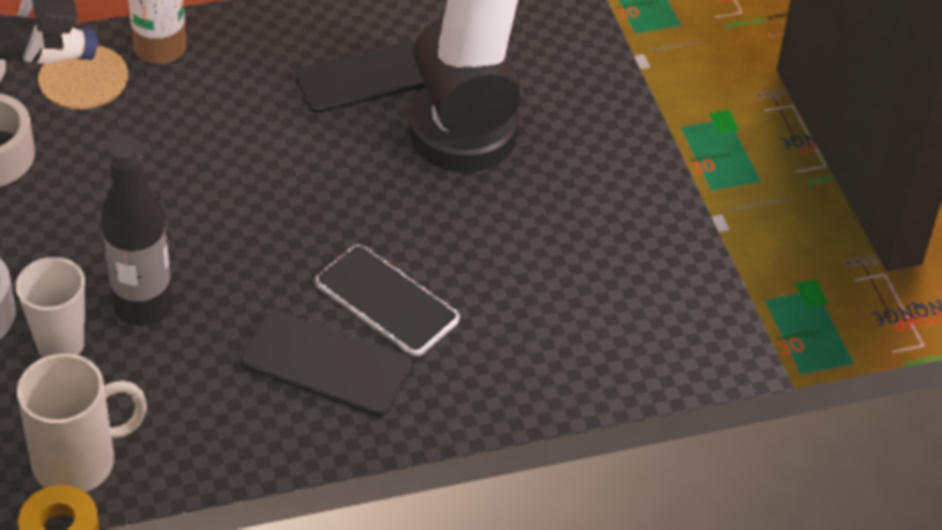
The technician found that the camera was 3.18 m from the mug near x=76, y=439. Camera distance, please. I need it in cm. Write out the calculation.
Depth ≈ 318.0 cm (as stated)
No estimate is needed, so the answer is 318.0 cm.
